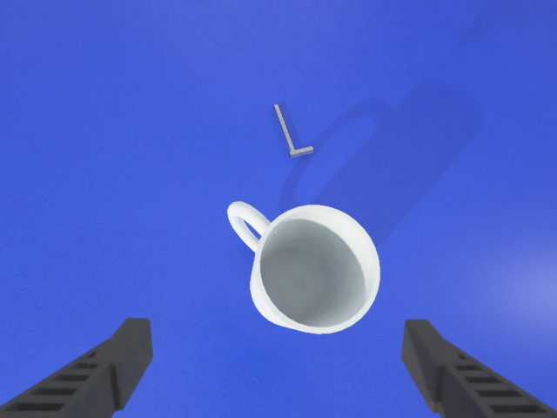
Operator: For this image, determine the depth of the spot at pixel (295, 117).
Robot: roughly 33.9 centimeters
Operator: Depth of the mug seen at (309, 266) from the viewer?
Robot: roughly 28.4 centimeters
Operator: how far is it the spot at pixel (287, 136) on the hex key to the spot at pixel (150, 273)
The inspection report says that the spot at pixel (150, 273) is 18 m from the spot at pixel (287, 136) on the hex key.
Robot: It looks closer to 18.5 centimeters, so I'd double-check that 18 m.
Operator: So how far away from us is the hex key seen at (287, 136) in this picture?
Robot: roughly 32.2 centimeters
